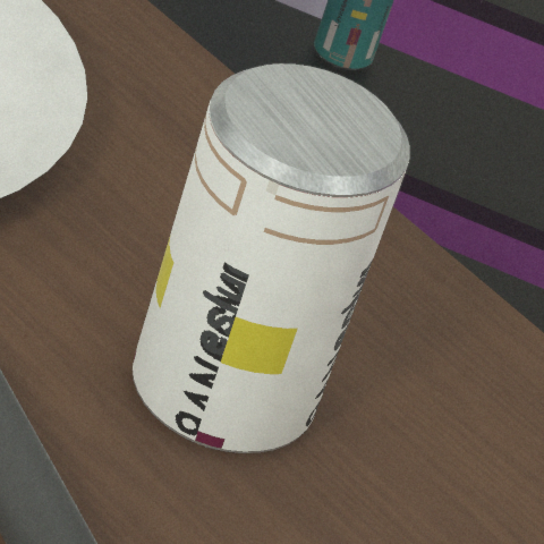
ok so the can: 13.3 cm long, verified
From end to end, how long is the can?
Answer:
13.3 cm
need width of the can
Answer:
roughly 6.5 cm
